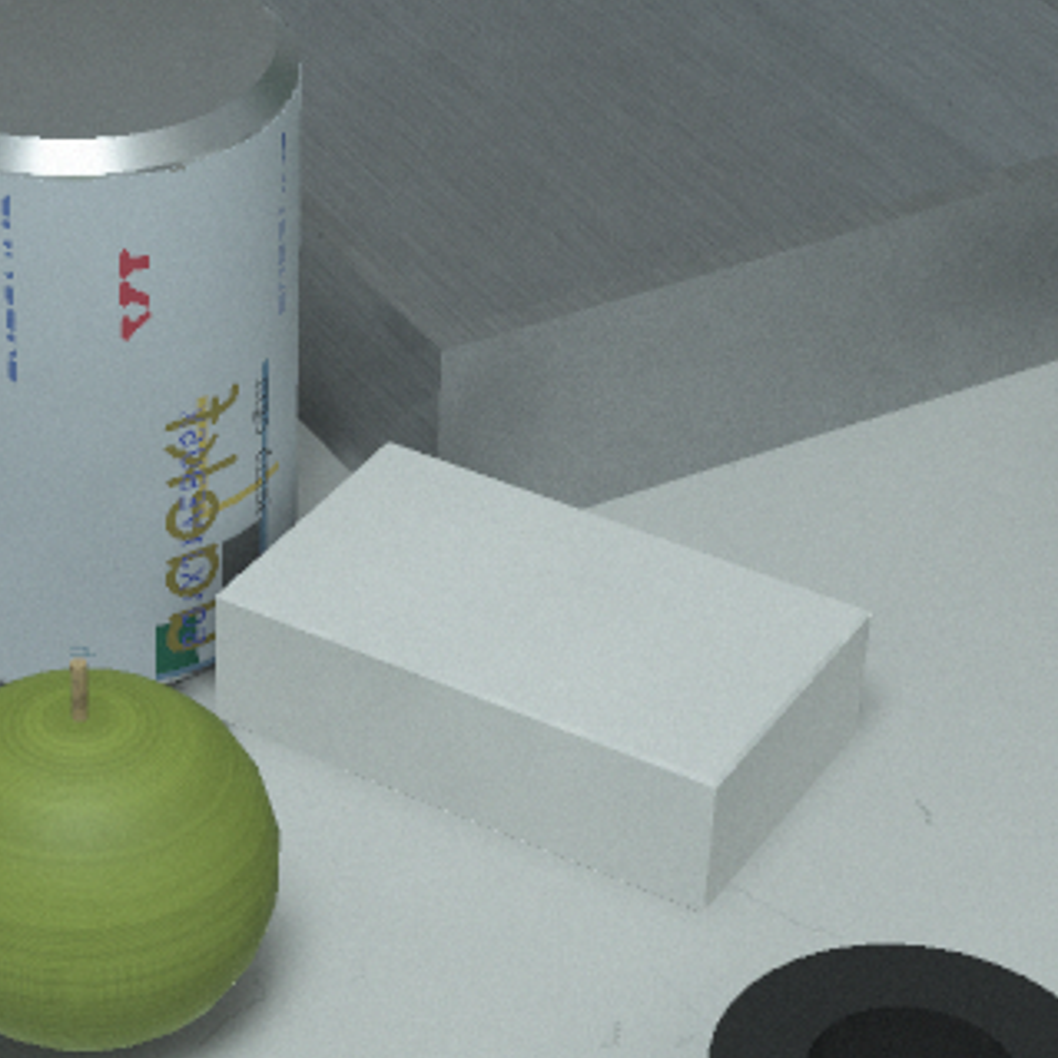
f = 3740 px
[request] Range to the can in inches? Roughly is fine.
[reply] Roughly 24 in.
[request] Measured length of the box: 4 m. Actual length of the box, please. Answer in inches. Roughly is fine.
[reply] I think there's been a mix-up: it looks like 4 in, not 4 m.
